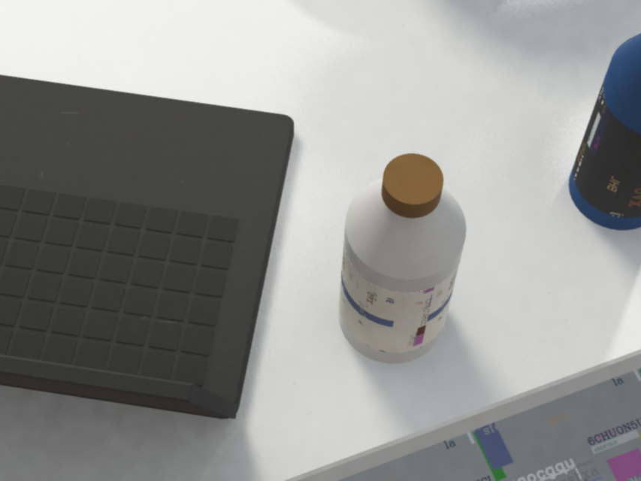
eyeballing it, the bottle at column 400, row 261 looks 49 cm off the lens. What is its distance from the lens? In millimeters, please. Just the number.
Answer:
633
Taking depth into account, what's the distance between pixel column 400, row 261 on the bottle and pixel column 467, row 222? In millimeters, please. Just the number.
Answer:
154
